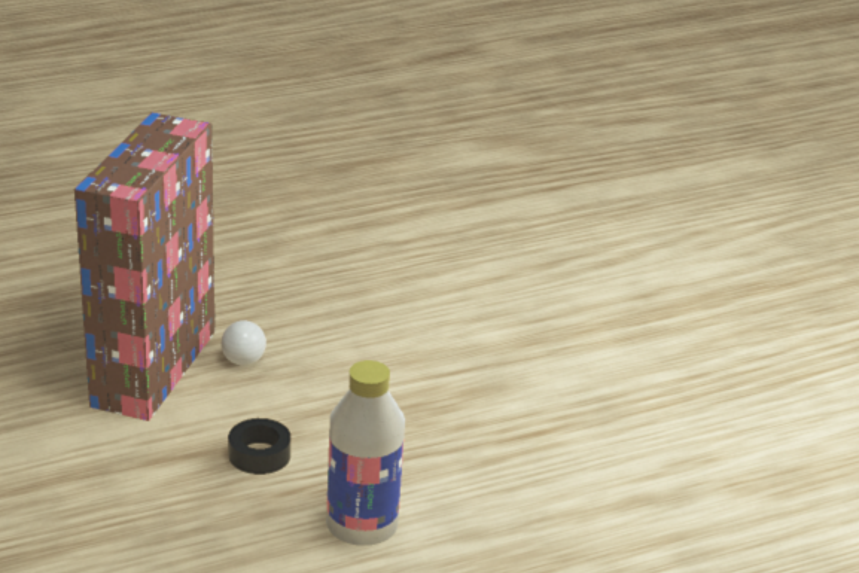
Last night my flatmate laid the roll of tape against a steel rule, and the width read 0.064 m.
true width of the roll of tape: 0.064 m
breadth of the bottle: 0.068 m
